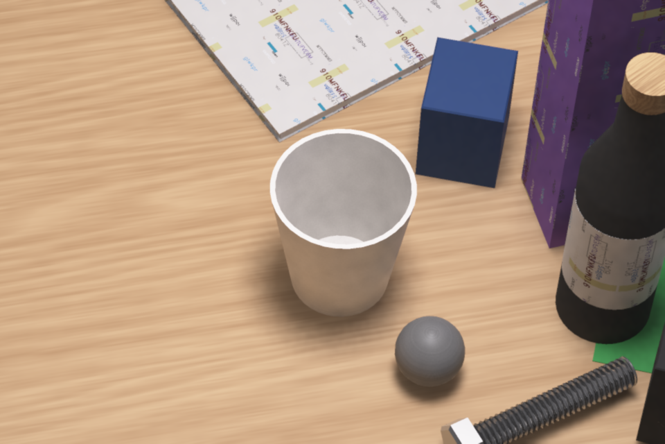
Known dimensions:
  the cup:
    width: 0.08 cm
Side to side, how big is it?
Roughly 0.08m. The 0.08 cm figure must have the wrong number or unit.
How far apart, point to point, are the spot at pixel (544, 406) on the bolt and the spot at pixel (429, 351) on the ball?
roughly 0.08m
